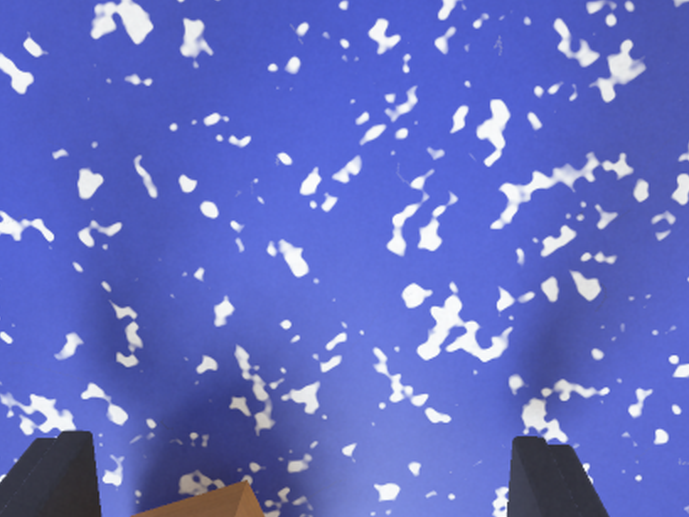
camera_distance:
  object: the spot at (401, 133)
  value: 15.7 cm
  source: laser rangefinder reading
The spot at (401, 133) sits 15.7 cm from the camera.
